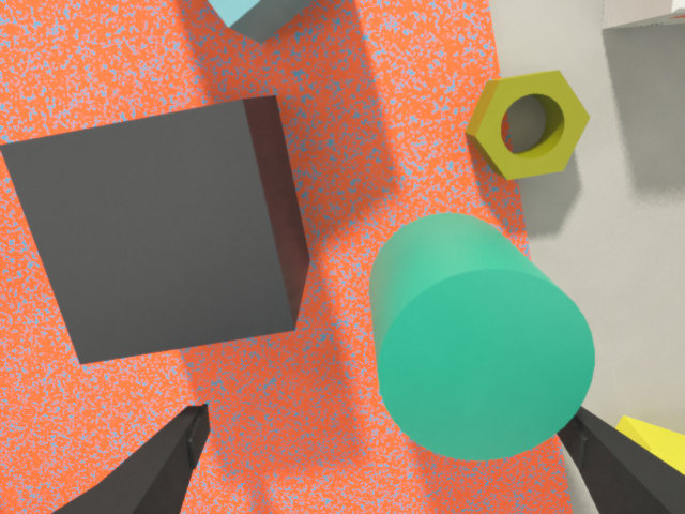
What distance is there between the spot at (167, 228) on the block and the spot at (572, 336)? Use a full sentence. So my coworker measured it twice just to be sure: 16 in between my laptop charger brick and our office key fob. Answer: The segment joining the spot at (167, 228) on the block and the spot at (572, 336) has a length of 3.5 in.
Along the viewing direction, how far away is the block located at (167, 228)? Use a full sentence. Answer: In camera coordinates, the block located at (167, 228) has a depth of 4.3 in.
